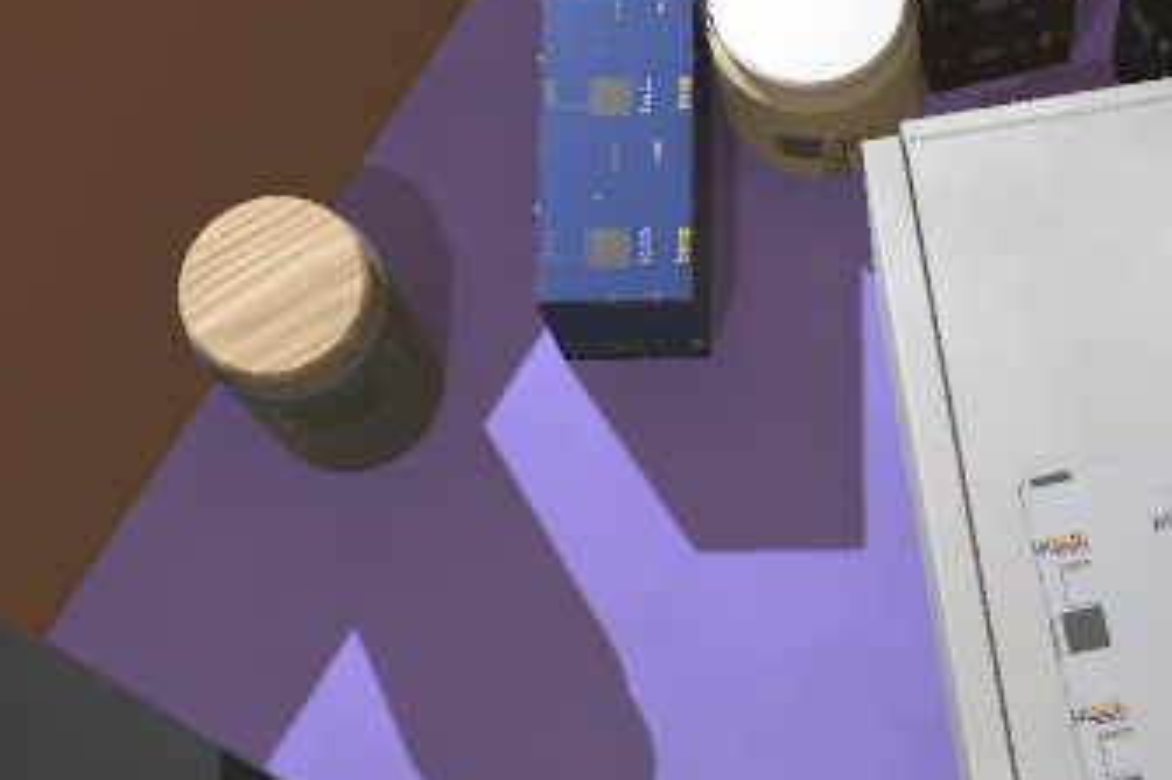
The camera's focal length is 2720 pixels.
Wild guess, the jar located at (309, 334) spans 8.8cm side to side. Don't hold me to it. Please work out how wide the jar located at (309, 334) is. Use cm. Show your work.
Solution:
Distance ≈ 100.7 cm
Opposite edges: (243, 403), (384, 263)
Size in pixels = sqrt((384 - 243)^2 + (403 - 263)^2) = 199 px
Physical size = distance * size in pixels / focal length = 100.7 * 199 / 2720 = 7.4 cm
